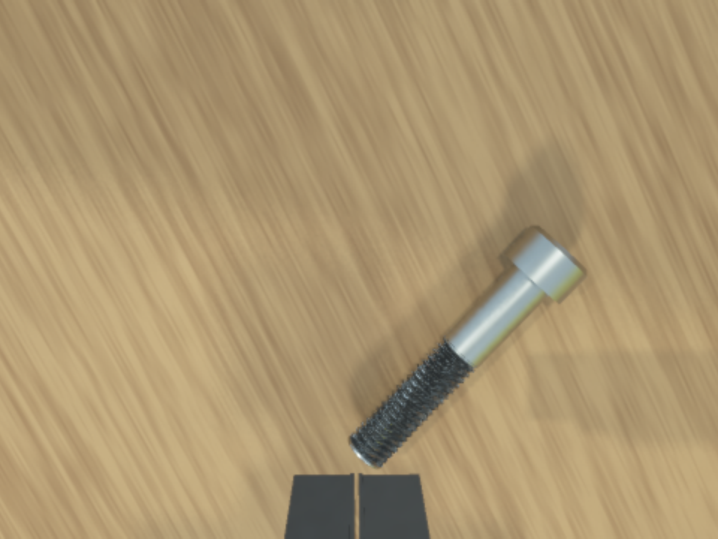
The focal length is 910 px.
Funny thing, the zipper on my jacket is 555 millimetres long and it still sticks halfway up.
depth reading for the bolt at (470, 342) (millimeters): 223
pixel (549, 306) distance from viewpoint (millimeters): 237
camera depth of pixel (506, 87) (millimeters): 227
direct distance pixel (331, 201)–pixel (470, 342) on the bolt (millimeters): 50
